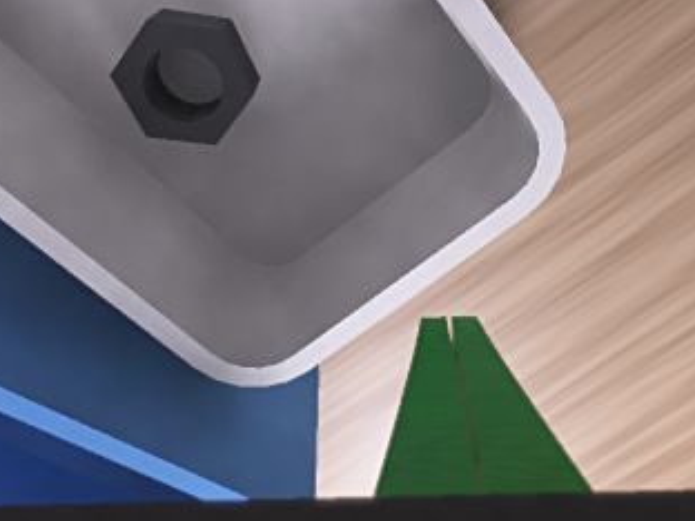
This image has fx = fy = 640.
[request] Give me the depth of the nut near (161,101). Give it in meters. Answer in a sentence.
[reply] The camera is 0.22 m from the nut near (161,101).
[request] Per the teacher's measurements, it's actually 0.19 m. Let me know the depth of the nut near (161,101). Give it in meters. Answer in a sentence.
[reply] That's 0.19 m.
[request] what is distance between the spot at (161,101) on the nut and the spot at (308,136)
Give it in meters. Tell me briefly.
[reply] 0.05 m
